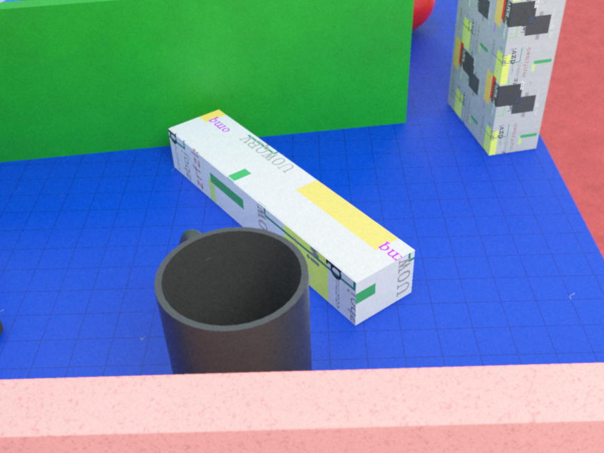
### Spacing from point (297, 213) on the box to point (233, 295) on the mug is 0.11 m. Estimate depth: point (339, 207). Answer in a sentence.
The depth is 0.521 m.

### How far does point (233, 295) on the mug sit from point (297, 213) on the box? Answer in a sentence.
No need to estimate: it's 0.11 m.

